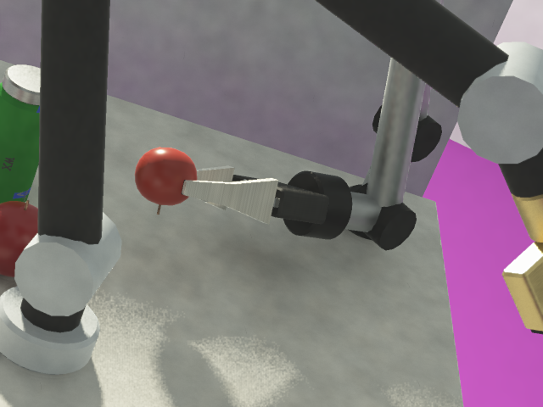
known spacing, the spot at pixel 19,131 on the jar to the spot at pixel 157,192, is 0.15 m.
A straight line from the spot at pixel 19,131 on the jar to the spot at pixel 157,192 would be 0.15 m long.
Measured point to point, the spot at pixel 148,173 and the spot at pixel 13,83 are 0.16 m apart.
